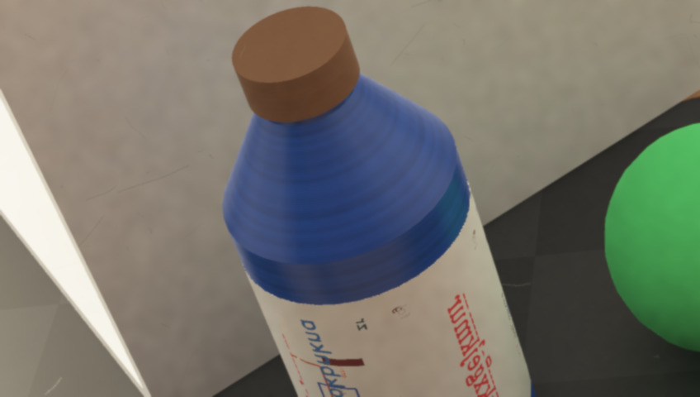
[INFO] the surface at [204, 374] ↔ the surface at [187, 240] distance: 0.051 m.
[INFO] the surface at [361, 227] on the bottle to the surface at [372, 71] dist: 0.111 m.
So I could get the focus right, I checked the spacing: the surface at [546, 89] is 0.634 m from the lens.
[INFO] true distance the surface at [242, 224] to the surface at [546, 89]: 0.15 m.
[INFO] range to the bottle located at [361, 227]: 0.503 m.
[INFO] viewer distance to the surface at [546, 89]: 0.634 m.
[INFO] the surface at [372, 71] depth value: 0.597 m.
